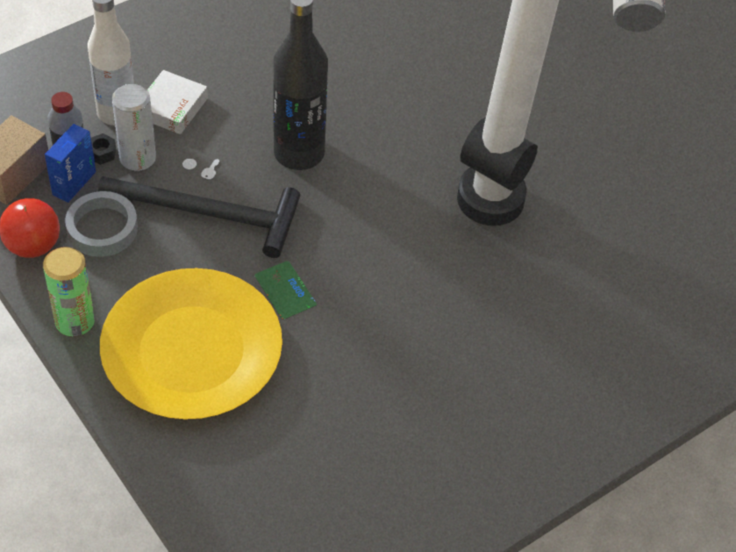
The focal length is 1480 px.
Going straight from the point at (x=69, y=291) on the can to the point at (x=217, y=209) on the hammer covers 0.28 m.
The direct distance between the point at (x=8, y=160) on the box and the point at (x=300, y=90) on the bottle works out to 0.42 m.
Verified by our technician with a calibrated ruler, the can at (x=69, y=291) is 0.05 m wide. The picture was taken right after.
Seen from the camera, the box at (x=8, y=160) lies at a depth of 2.02 m.
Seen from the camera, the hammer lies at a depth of 2.02 m.
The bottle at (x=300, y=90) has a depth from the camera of 1.97 m.
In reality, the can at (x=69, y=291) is 0.05 m wide.
